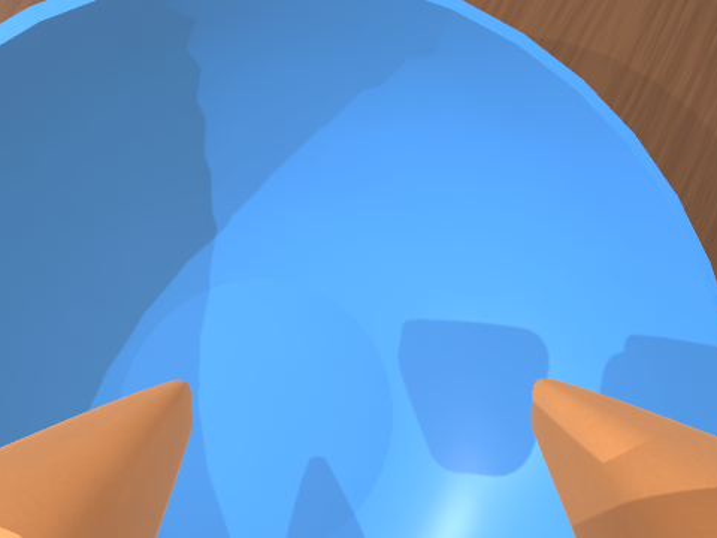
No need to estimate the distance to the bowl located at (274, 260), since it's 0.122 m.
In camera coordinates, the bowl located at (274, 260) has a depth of 0.122 m.
